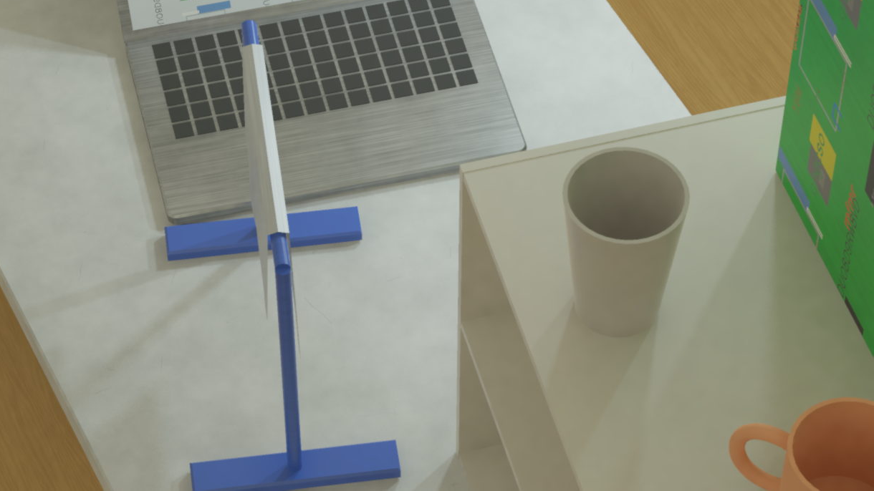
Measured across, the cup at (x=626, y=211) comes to 0.07 m.
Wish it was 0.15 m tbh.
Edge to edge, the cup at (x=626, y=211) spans 0.07 m.
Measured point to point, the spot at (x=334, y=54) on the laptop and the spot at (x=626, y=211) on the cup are 0.67 m apart.
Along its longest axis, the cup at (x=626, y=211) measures 0.13 m.
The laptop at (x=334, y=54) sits 2.48 m from the camera.
